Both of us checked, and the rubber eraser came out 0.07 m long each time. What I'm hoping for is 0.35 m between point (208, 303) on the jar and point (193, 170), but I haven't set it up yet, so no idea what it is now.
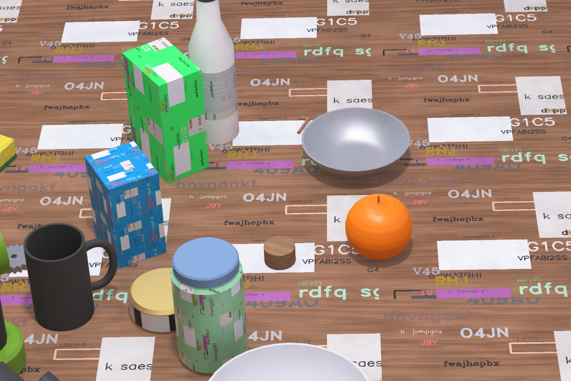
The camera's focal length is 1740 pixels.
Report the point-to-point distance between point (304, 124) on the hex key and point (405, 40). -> 0.26 m
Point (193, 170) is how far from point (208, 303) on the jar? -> 0.4 m
